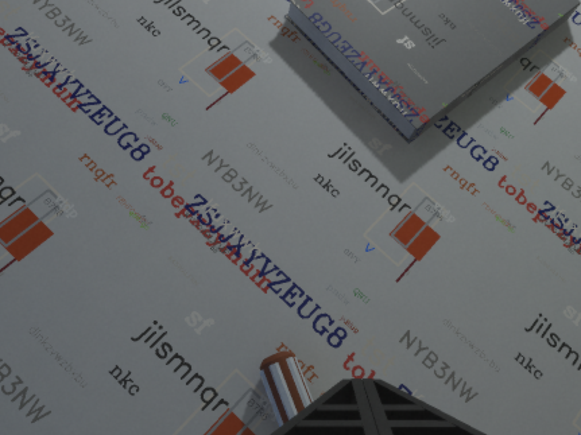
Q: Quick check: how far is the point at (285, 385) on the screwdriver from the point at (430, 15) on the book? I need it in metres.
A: roughly 0.278 m
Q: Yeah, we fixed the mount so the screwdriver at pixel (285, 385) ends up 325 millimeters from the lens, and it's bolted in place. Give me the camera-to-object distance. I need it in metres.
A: 0.325 m
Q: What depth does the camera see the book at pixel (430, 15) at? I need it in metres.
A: roughly 0.434 m
